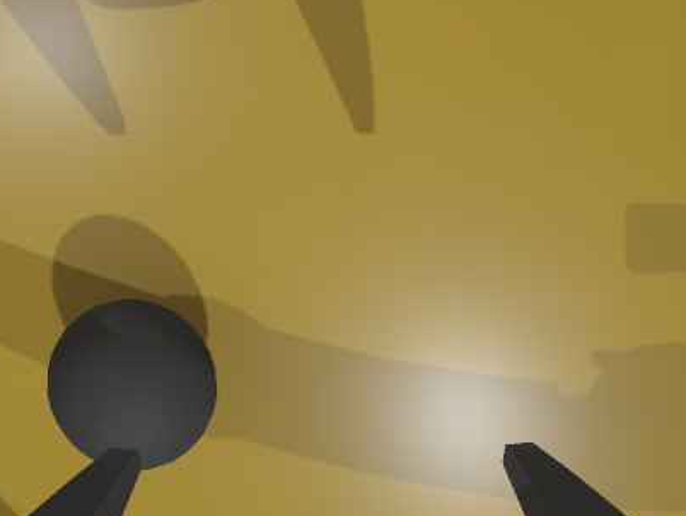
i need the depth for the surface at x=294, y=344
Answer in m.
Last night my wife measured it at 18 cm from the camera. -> 0.18 metres
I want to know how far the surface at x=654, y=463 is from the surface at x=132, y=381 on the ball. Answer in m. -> 0.196 metres
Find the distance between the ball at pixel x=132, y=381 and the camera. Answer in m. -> 0.133 metres
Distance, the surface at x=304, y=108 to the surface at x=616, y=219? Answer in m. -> 0.107 metres
